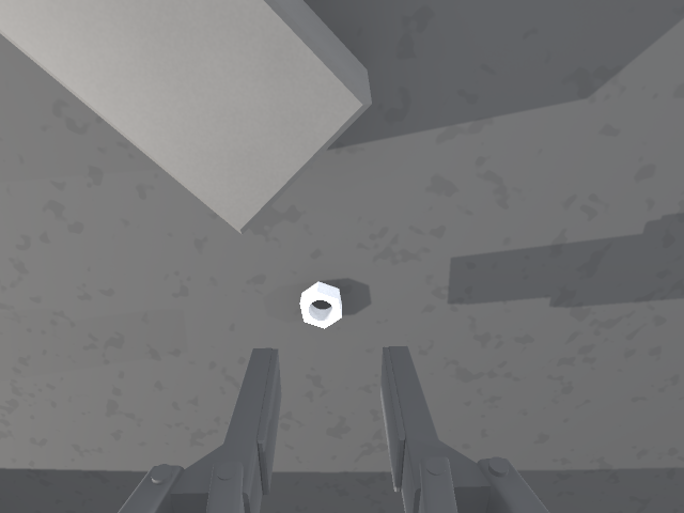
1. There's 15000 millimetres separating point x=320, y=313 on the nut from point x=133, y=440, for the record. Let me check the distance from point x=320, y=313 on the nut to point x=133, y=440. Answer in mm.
Roughly 133 millimetres. The 15000 millimetres figure must have the wrong number or unit.
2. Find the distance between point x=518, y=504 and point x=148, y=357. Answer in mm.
175 millimetres
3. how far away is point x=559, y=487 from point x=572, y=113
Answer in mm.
201 millimetres
